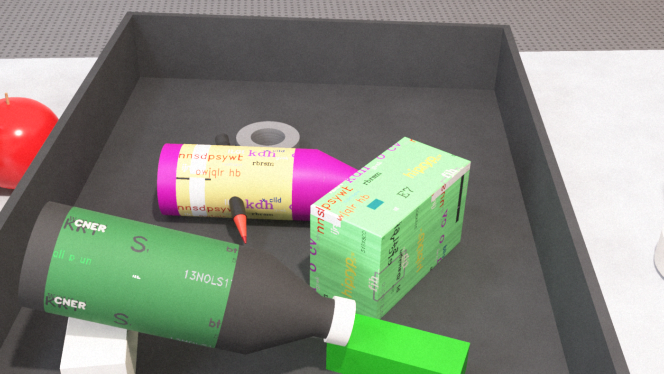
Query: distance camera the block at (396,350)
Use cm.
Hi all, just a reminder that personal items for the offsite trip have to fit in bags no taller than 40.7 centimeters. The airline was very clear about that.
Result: 54.6 cm
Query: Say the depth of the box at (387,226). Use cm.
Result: 57 cm
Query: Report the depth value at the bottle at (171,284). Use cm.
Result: 49.9 cm
